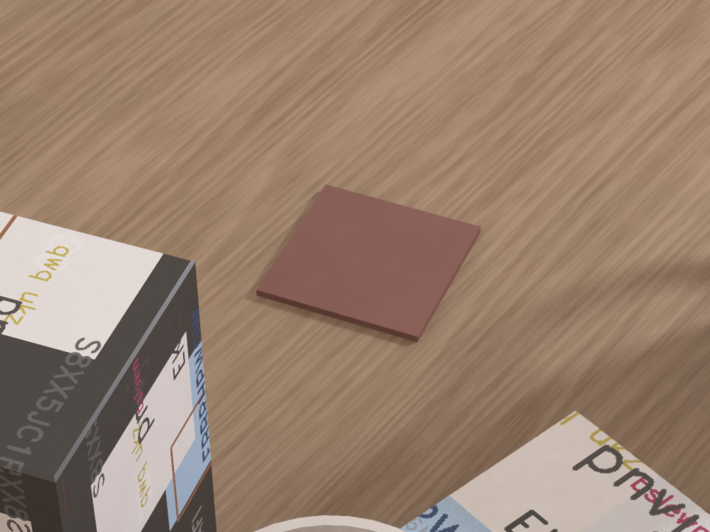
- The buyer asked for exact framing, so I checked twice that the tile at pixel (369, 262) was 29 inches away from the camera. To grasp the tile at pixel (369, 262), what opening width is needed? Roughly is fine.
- around 2 inches
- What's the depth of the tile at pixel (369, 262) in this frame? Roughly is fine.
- 29 inches
